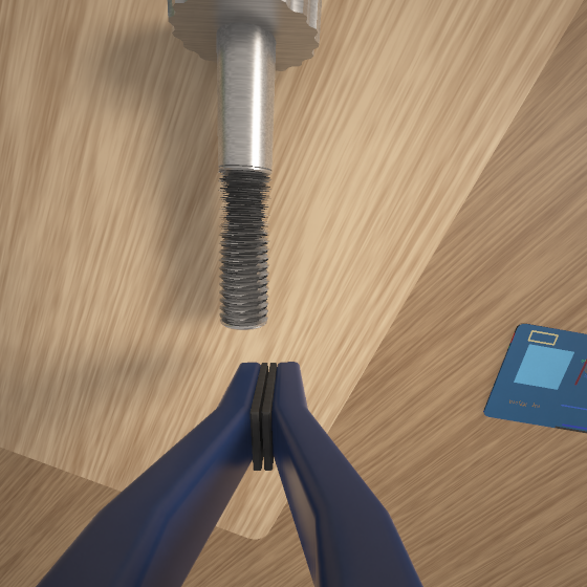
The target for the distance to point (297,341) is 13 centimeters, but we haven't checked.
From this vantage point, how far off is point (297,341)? The distance from the camera to point (297,341) is 15 centimeters.
